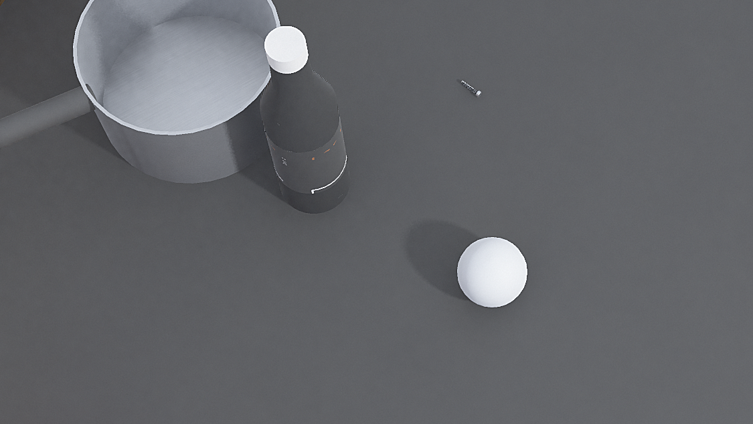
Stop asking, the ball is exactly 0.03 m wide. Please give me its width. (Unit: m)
0.03
